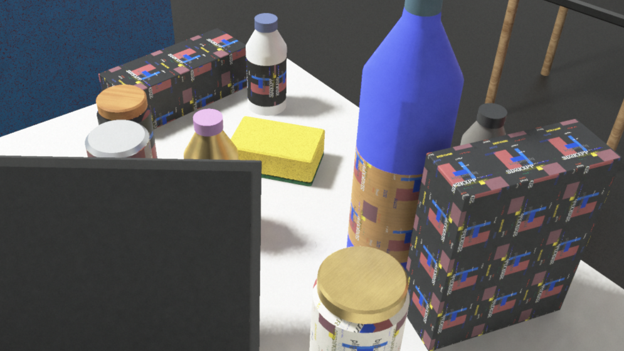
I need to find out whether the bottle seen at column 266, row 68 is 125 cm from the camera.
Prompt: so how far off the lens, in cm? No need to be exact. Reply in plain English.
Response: 91 cm or so.

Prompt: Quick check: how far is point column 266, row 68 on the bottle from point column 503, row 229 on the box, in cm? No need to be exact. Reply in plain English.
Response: About 44 cm, straight-line.

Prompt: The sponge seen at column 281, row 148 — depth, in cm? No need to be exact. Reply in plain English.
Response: It's 84 cm away.

